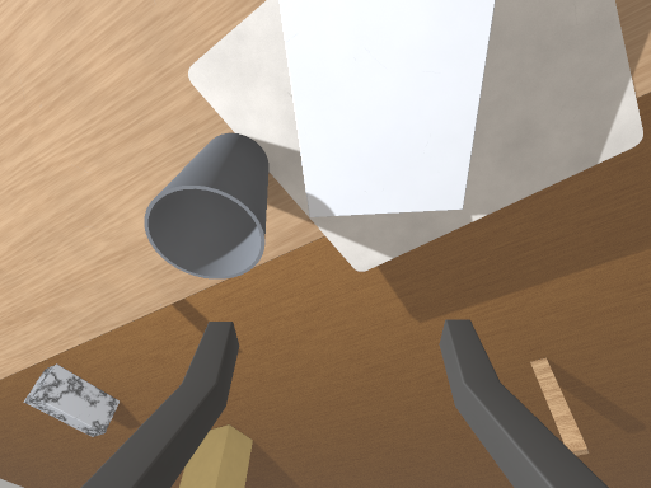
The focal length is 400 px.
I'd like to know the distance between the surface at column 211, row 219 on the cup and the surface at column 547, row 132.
31.5cm
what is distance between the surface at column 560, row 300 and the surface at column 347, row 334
102cm
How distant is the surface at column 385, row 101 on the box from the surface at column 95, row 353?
251.2cm
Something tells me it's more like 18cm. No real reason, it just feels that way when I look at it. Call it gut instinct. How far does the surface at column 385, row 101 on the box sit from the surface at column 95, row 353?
251.2cm
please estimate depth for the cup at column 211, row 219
37cm
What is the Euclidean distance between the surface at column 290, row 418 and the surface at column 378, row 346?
97.1cm
